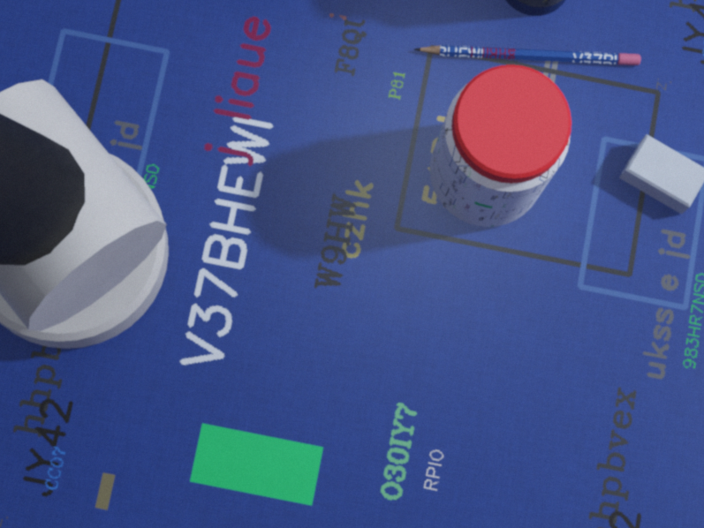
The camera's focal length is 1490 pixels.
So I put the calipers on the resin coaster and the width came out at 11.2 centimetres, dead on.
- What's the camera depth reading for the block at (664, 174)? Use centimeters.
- 92.2 centimetres.
